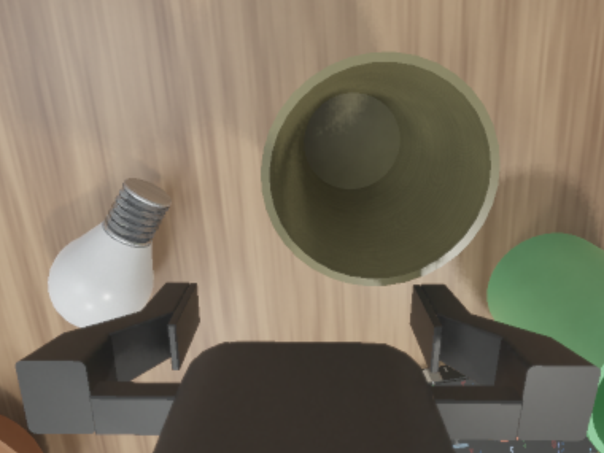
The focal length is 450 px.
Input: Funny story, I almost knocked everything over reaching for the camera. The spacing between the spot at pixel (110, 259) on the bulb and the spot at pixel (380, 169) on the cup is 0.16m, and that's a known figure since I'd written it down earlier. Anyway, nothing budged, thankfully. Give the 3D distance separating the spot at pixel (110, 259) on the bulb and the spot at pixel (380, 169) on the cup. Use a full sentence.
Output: The segment joining the spot at pixel (110, 259) on the bulb and the spot at pixel (380, 169) on the cup has a length of 0.16m.
